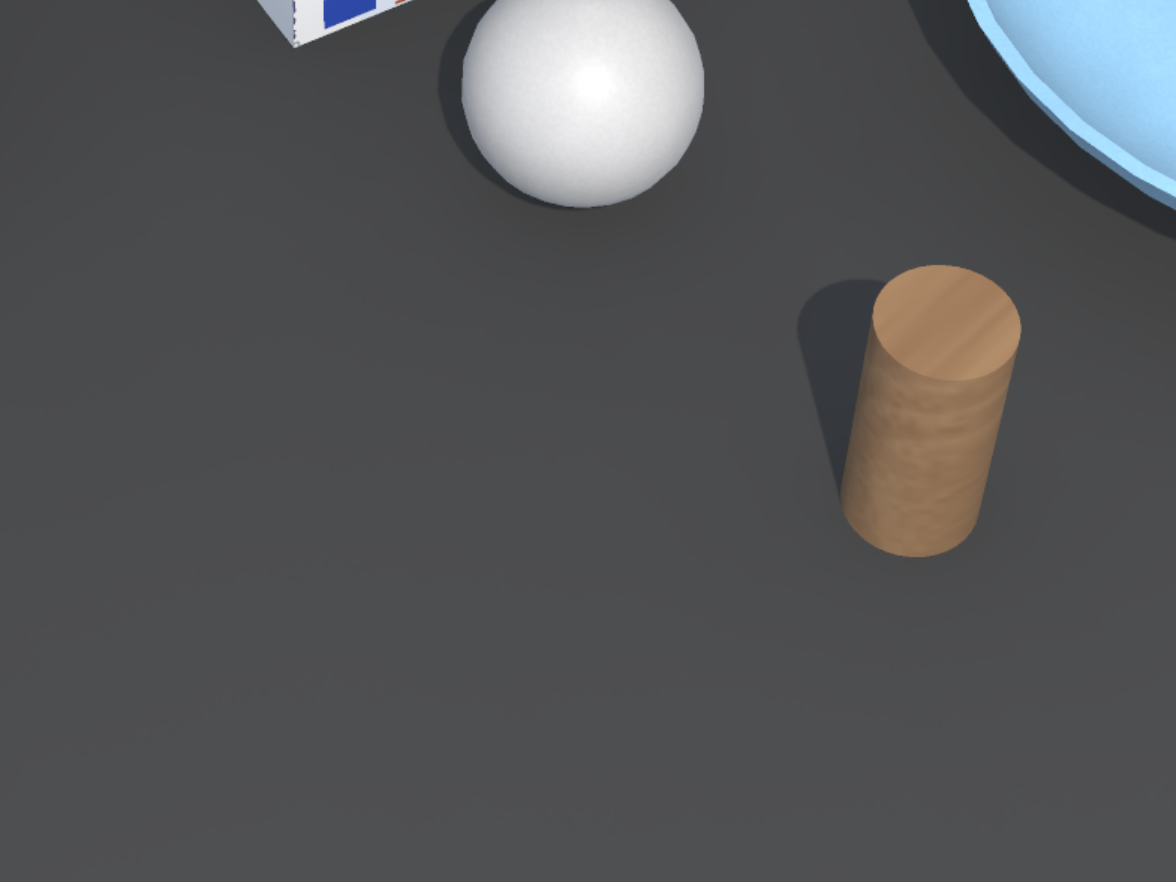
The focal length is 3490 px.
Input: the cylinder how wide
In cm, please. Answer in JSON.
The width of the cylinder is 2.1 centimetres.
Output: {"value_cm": 2.1}
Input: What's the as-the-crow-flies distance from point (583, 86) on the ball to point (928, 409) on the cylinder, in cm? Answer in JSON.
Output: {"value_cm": 8.1}
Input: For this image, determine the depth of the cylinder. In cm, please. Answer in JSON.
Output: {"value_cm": 50.4}
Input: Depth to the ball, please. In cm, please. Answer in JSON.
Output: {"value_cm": 54.3}
